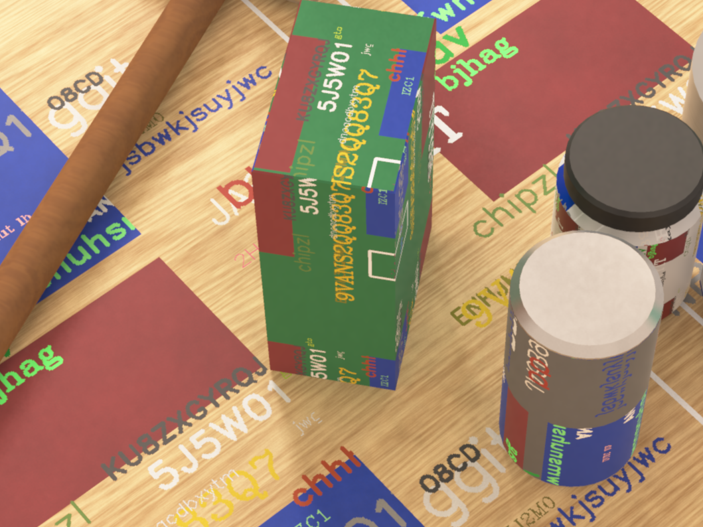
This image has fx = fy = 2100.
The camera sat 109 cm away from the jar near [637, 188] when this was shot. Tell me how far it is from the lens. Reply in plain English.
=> That's 109 cm.
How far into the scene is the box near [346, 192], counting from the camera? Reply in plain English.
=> The depth is 100.7 cm.
